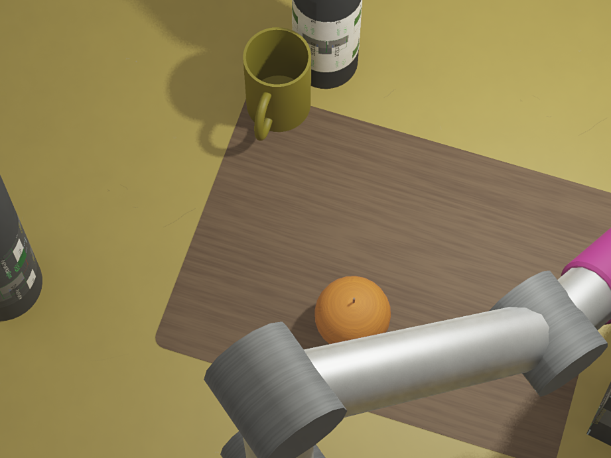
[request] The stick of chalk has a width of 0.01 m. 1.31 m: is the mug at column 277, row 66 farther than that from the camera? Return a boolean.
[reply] true
